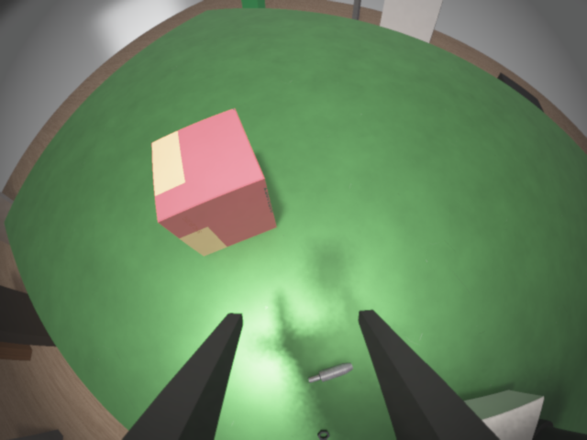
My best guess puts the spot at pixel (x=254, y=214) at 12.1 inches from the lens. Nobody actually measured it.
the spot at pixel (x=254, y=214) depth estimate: 7.3 inches
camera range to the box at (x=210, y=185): 5.8 inches
